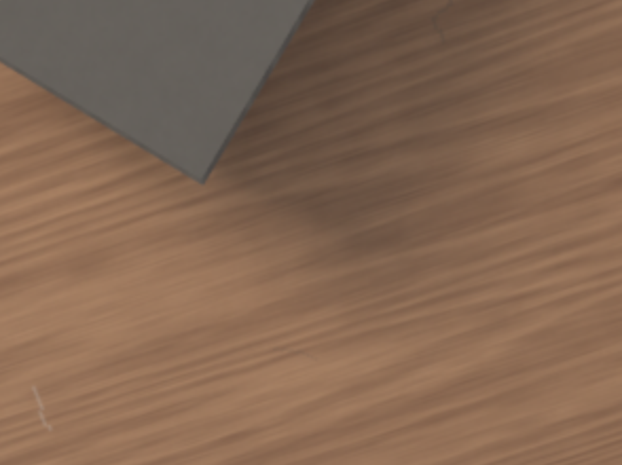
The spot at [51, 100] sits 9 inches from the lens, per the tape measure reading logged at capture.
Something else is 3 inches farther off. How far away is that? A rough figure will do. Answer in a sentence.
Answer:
It works out to 12 inches.
